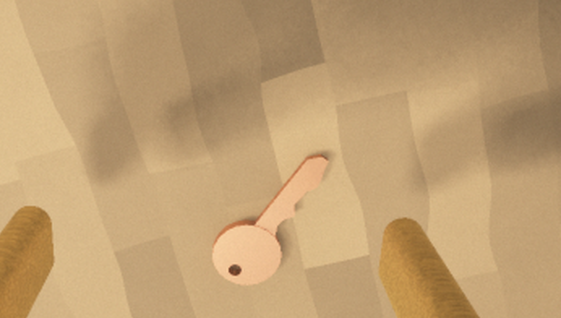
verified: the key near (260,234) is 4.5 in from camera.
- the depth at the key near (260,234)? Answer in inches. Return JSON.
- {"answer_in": 4.5}
